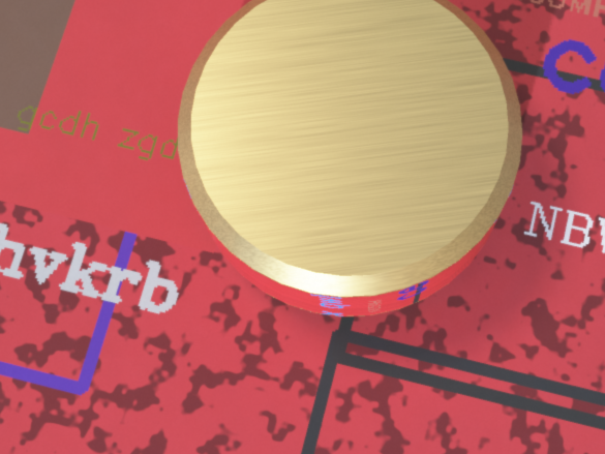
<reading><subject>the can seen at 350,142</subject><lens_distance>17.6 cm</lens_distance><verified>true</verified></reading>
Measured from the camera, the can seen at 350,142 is 17.6 cm away.
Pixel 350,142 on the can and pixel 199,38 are 5.1 cm apart.
